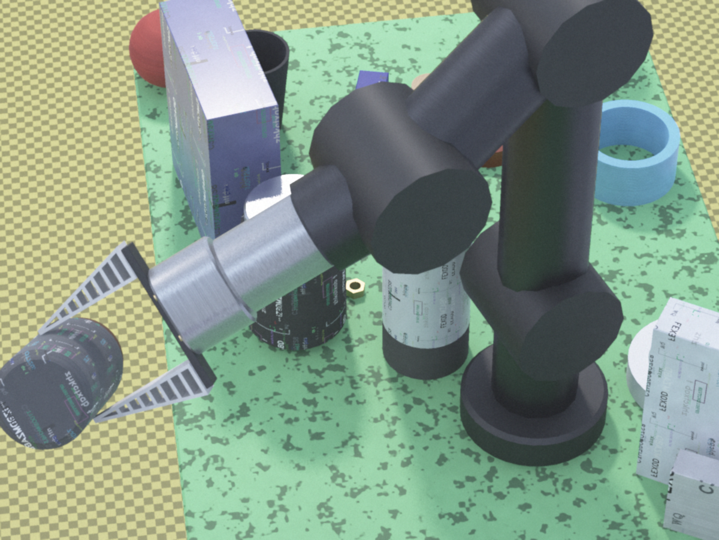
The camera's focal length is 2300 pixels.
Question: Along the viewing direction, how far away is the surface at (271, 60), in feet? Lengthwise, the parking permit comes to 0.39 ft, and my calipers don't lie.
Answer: about 7 ft

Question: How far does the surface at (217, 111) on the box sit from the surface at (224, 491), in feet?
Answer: about 1 ft

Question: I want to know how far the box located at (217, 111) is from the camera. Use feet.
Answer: about 6 ft

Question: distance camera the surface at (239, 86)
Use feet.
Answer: about 6 ft

